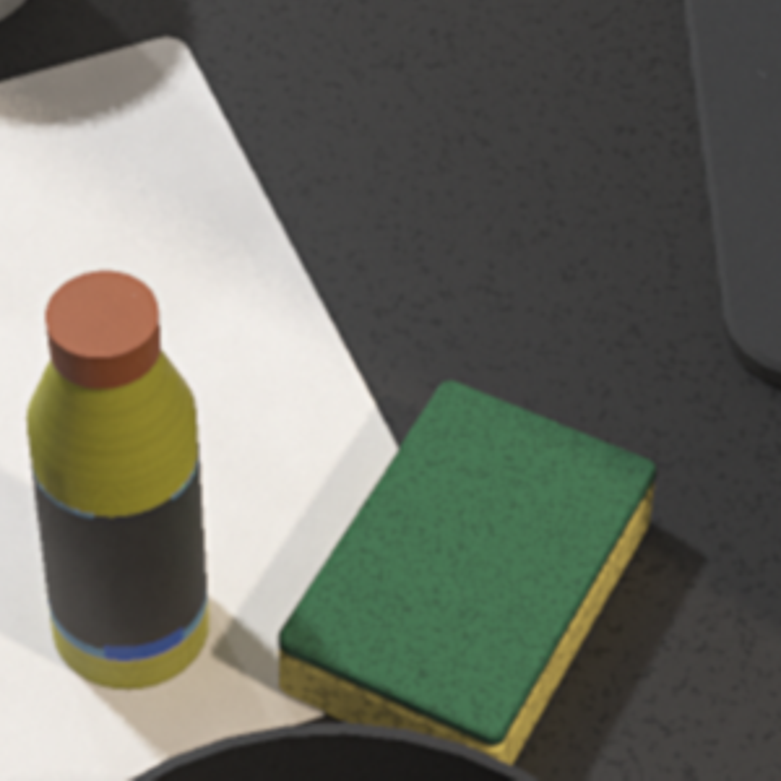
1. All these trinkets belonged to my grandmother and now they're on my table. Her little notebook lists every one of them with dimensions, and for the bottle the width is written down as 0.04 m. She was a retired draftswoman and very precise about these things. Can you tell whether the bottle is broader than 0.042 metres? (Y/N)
N
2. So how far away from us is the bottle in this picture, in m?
In camera coordinates, the bottle has a depth of 0.695 metres.
